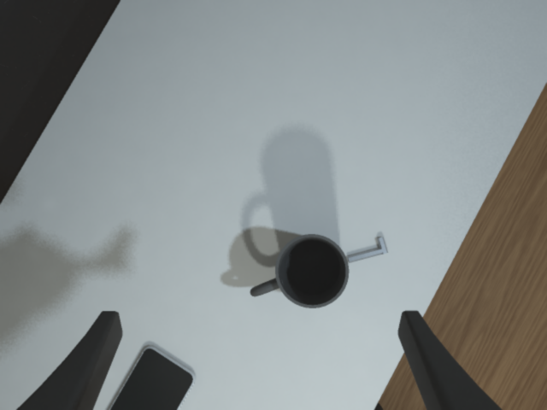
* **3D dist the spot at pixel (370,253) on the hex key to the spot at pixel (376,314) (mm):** 73
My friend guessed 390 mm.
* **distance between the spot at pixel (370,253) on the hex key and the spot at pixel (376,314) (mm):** 73
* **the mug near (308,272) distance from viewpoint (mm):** 514
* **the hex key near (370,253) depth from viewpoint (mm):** 506
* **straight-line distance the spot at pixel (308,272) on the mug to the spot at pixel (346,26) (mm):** 318
